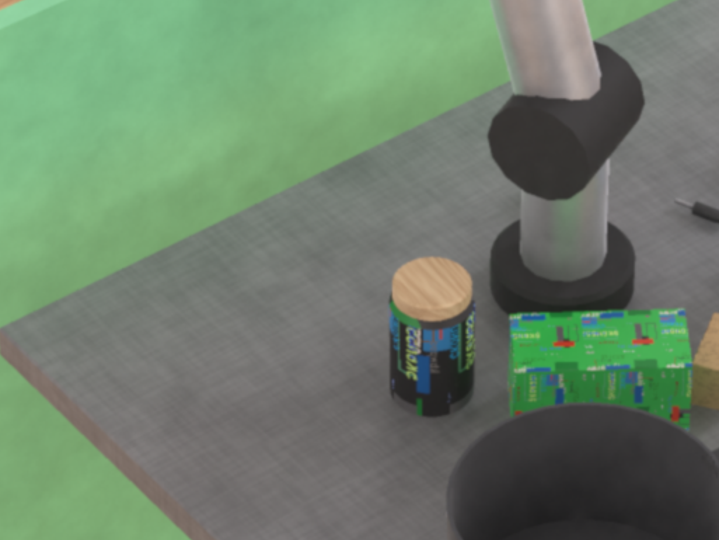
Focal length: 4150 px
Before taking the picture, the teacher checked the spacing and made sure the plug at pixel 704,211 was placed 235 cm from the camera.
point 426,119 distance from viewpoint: 253 cm
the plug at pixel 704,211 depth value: 235 cm
